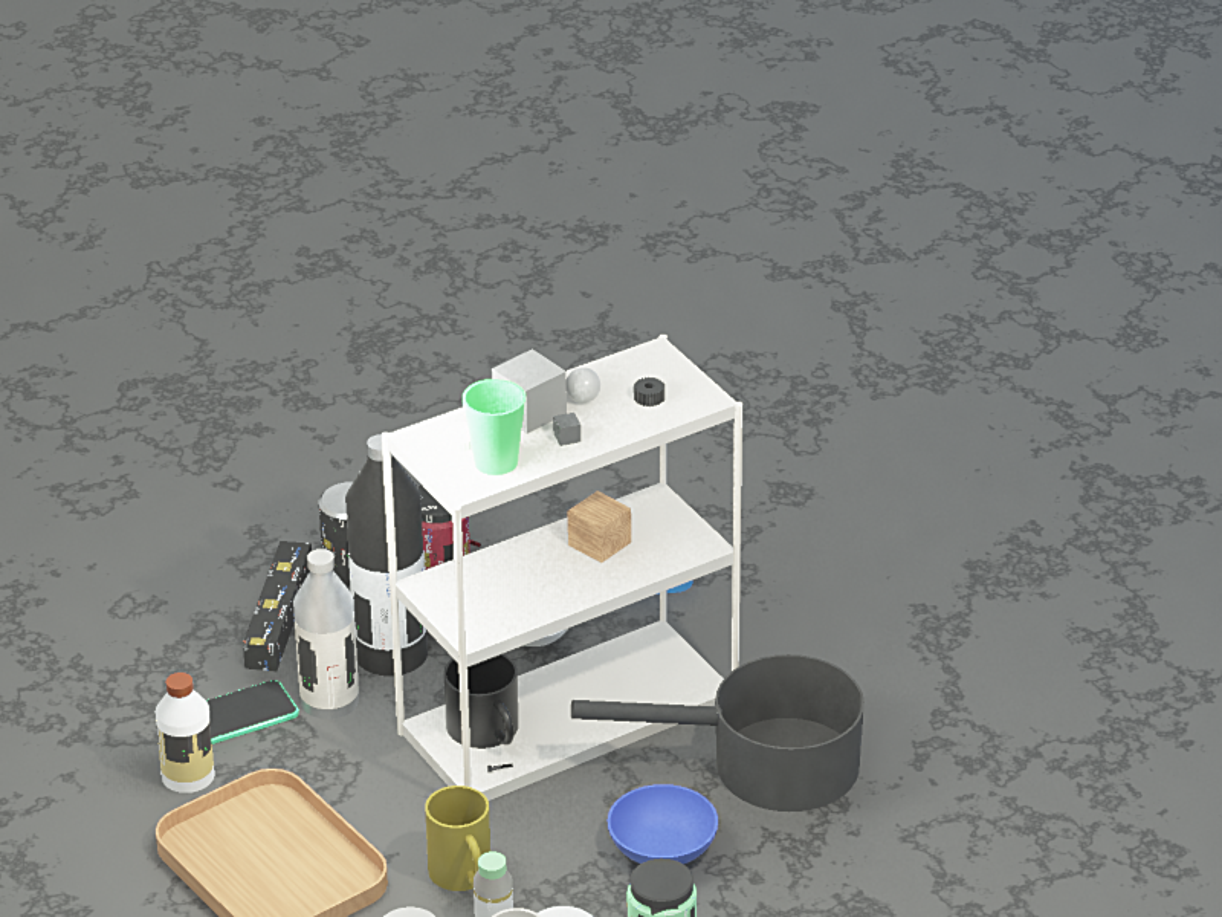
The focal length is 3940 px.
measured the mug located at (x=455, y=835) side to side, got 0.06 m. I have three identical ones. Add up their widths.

It works out to 0.18 m.

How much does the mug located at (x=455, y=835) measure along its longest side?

0.1 m.

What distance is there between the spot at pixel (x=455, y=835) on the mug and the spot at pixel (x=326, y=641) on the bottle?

0.3 m

